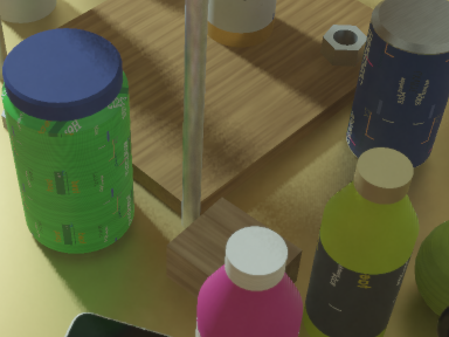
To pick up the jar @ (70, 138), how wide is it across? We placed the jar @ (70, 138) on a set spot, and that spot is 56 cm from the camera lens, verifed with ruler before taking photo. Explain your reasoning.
Depth: about 56.0 cm (as stated)
Endpoints: (12, 152), (130, 129)
Size in pixels = sqrt((130 - 12)^2 + (152 - 129)^2) = 120 px
Focal length: about 890 px
Actual size = depth * size in pixels / focal length = 56.0 * 120 / 890 = 7.6 cm
